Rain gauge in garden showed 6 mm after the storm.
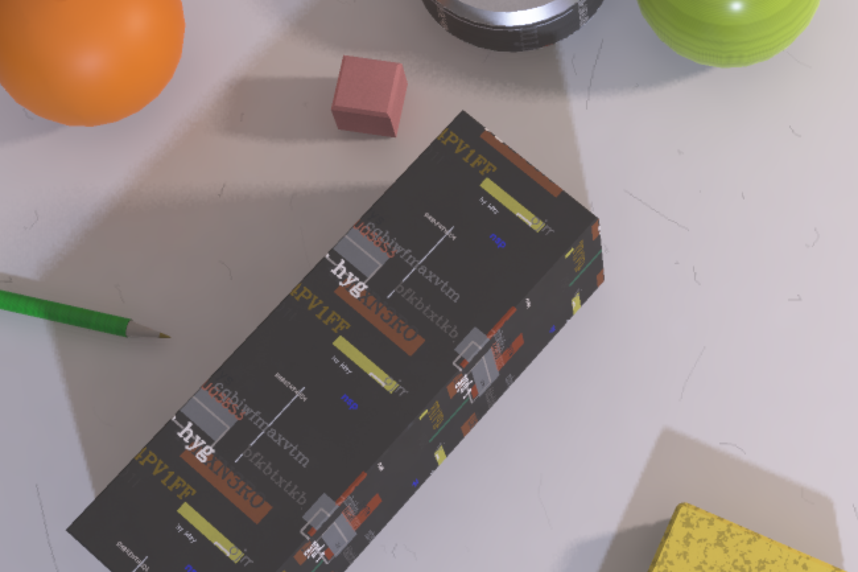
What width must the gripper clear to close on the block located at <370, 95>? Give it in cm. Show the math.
Distance from the camera ≈ 89.9 cm
Endpoints: (335, 91), (403, 101)
Size in pixels = √((403 - 335)² + (101 - 91)²) = 69 px
Focal length ≈ 2240 px
Real size = distance from the camera × size in pixels / focal length = 89.9 × 69 / 2240 = 2.8 cm
